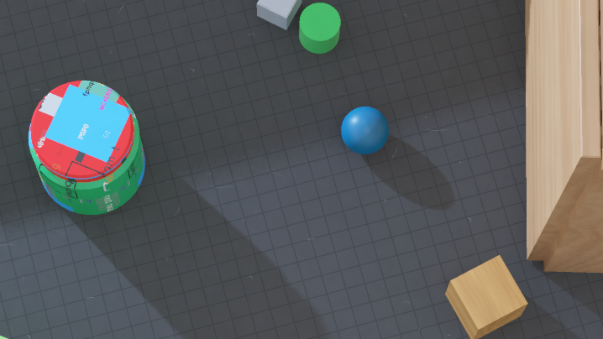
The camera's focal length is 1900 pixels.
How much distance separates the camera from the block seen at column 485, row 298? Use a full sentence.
The block seen at column 485, row 298 sits 1.52 m from the camera.
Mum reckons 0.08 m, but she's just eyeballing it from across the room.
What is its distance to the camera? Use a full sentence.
Relative to the camera, the block seen at column 485, row 298 sits at a depth of 1.52 m.
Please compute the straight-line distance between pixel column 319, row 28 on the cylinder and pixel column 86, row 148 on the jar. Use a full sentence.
The vector from pixel column 319, row 28 on the cylinder to pixel column 86, row 148 on the jar has a length of 0.24 m.
